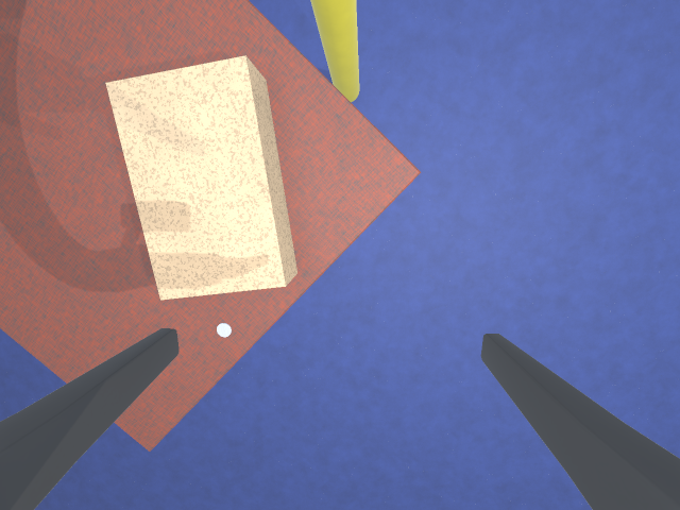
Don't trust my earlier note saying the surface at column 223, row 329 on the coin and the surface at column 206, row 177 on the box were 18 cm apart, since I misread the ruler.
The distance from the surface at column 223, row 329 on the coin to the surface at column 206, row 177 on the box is 22.9 cm.
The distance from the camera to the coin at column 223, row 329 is 44.4 cm.
